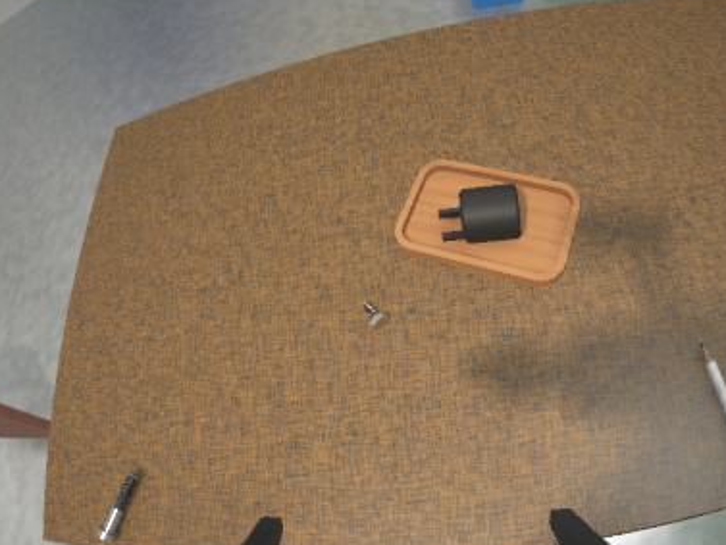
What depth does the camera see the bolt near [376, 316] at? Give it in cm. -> 40
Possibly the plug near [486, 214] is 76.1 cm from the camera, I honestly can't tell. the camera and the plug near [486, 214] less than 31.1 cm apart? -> Nope.
